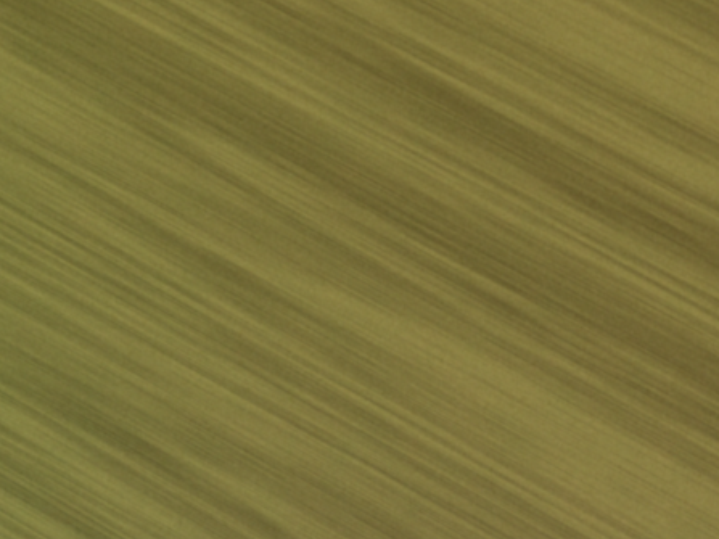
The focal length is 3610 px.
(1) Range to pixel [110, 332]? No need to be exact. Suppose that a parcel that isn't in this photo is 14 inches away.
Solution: About 18 inches
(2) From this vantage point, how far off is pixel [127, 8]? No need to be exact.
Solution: About 15 inches
